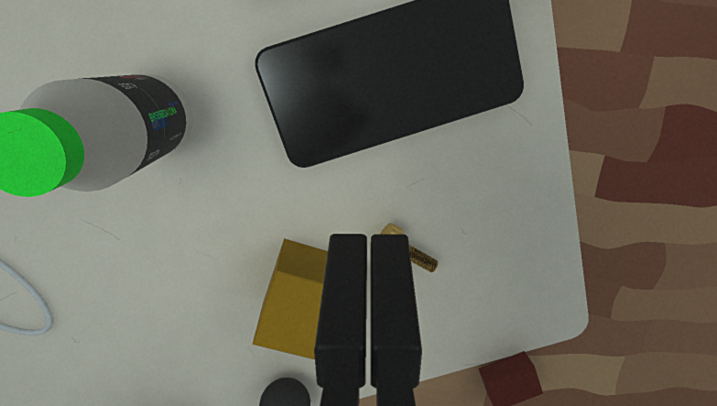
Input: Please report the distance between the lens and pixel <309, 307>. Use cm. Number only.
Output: 27.1
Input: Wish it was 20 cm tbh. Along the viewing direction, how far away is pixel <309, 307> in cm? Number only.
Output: 27.1
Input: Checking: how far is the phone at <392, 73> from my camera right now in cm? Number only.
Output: 27.6
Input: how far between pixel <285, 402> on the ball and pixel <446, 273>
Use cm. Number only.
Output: 14.5
